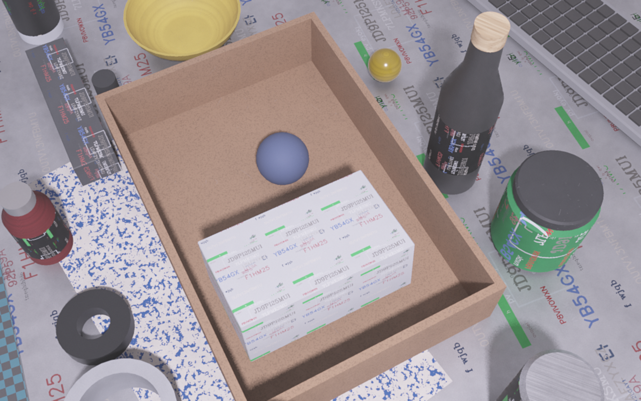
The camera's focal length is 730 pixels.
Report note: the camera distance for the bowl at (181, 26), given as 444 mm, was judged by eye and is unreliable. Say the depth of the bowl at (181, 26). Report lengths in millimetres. 915
